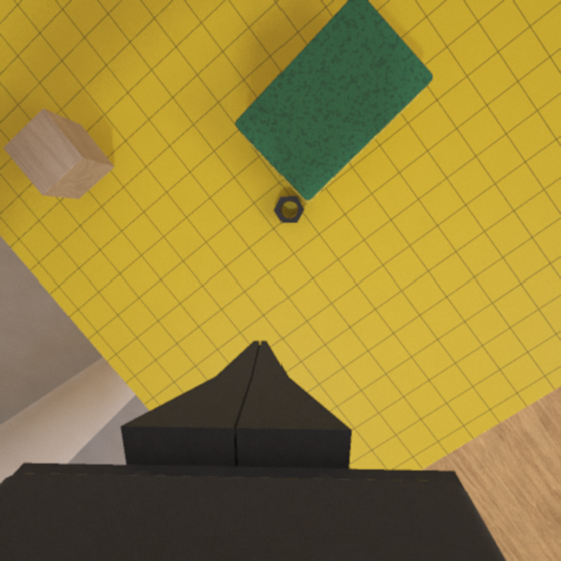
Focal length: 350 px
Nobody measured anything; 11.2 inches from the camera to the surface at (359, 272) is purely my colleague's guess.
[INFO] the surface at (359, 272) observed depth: 10.6 inches
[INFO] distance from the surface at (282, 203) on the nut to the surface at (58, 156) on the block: 6 inches
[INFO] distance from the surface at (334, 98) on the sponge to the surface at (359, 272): 4.8 inches
